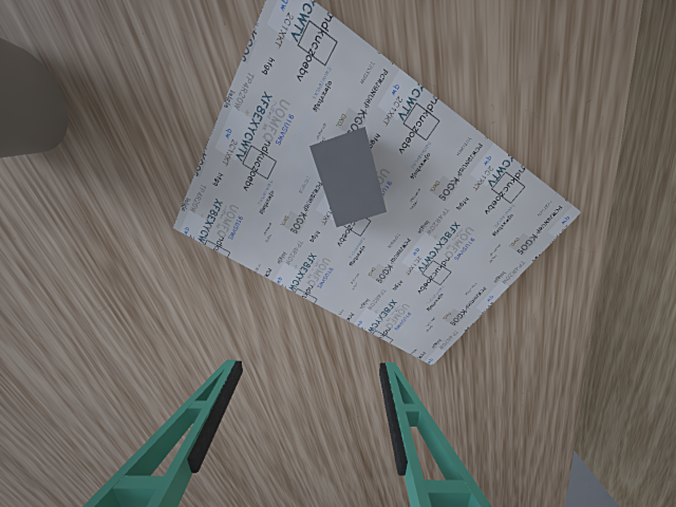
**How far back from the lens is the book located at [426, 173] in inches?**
6.3

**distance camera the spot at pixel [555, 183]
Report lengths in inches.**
6.8

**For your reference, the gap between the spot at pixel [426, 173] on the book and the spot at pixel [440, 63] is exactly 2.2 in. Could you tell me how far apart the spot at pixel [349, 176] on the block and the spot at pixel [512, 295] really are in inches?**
6

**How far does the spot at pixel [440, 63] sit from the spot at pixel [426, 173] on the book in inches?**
2.2

